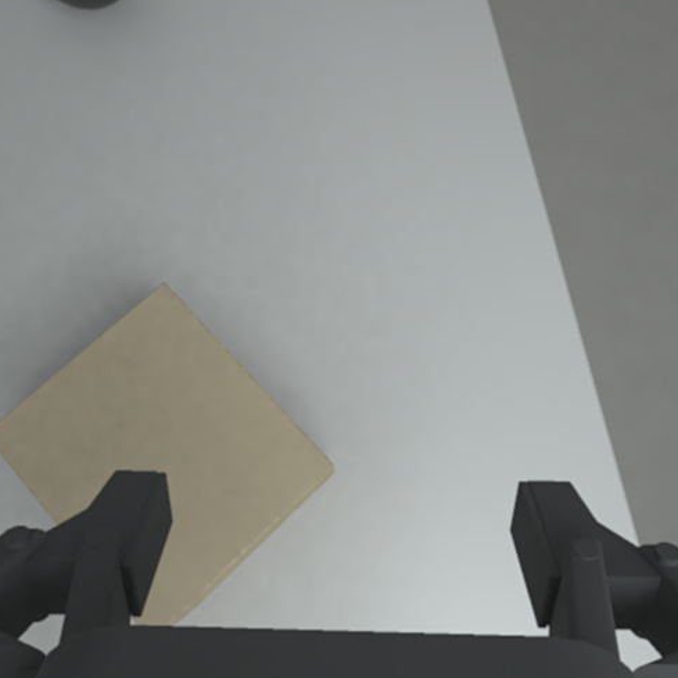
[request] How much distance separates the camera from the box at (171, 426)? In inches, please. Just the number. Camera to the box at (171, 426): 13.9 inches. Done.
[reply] 13.9
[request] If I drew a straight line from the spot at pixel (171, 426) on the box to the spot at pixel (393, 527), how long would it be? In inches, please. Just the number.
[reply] 6.4
